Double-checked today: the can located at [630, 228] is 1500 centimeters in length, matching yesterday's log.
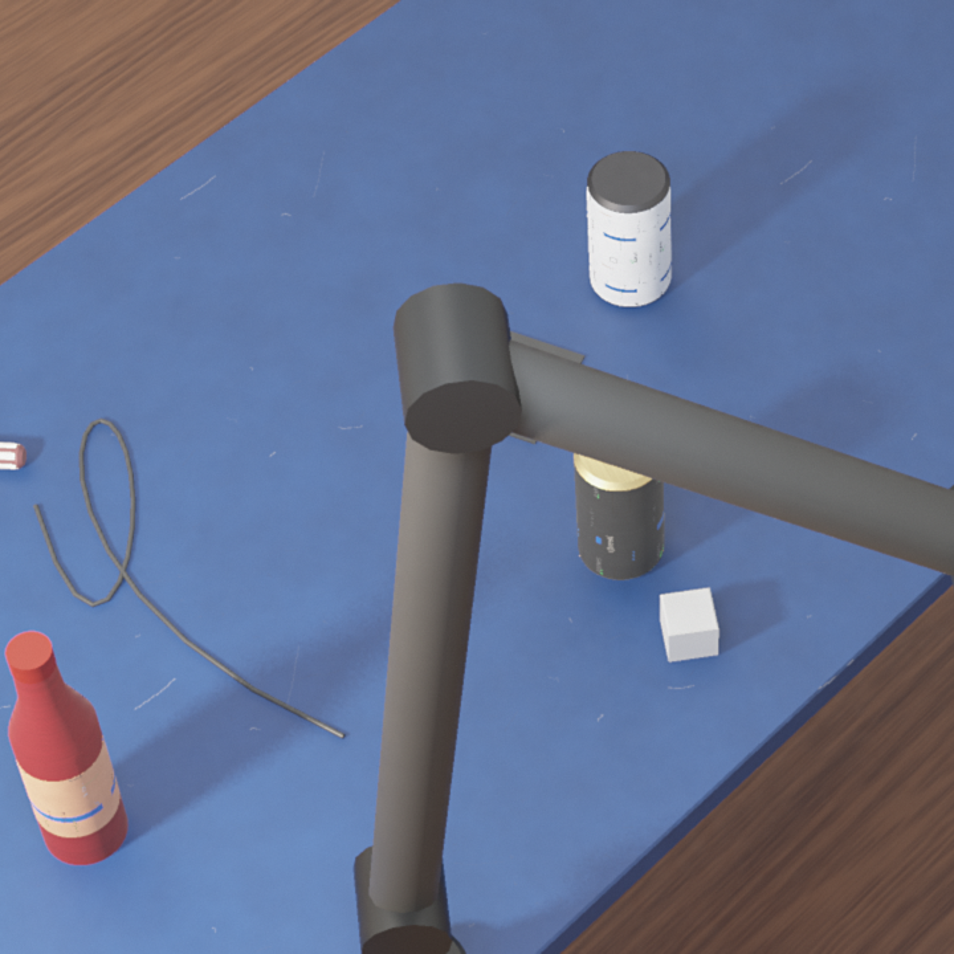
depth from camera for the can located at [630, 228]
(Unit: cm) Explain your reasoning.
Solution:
1500 centimeters can't be right, so I'll go by the picture.
Physical size ≈ 13.1 cm
Endpoints: (628, 151), (628, 306)
Size in pixels = 306 - 151 = 155 px
Focal length ≈ 2950 px
Depth = focal length · physical size / size in pixels = 2950 · 13.1 / 155 = 249.3 cm
